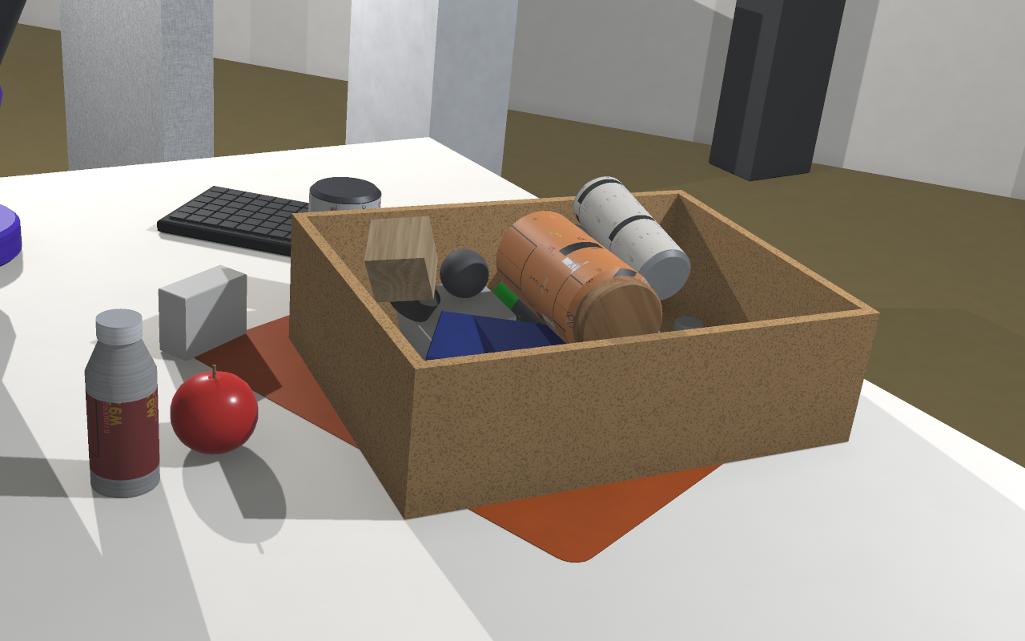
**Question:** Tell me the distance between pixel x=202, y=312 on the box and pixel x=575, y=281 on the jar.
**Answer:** Looks like 13.3 inches.

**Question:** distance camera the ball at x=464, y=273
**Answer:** Close to 40.8 inches.

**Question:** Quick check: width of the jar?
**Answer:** Something like 3 inches.

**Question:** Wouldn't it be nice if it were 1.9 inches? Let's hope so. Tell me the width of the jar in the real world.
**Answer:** Something like 3 inches.

